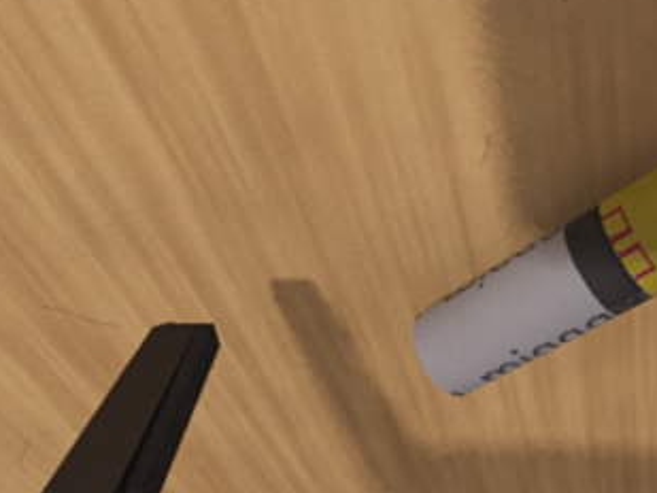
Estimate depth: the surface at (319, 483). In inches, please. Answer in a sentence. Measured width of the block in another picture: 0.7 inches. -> The depth at the surface at (319, 483) is 7 inches.
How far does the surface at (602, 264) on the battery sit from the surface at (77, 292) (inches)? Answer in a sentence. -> From the surface at (602, 264) on the battery to the surface at (77, 292) it is 4.1 inches.
